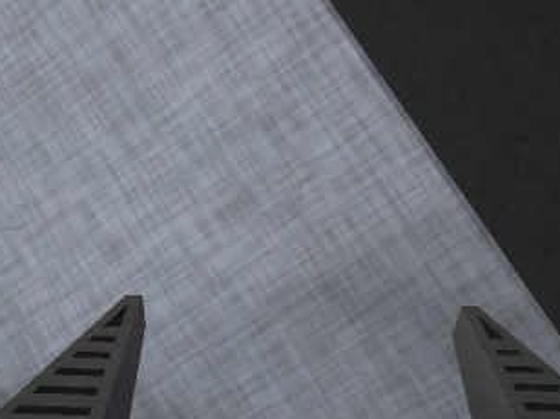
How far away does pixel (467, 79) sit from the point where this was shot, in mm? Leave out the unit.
753
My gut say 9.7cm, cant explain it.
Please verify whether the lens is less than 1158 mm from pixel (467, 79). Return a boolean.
true
